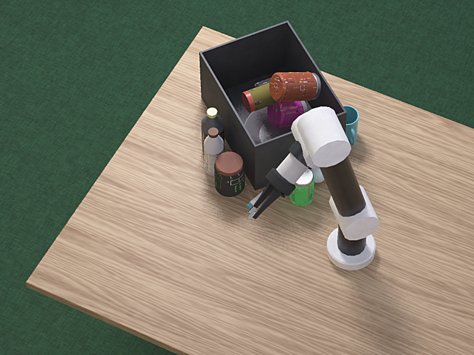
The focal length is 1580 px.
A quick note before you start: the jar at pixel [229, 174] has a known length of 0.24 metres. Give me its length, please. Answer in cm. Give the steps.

True size ≈ 24.0 cm (your figure)
No estimate is needed, so the answer is 24.0 cm.
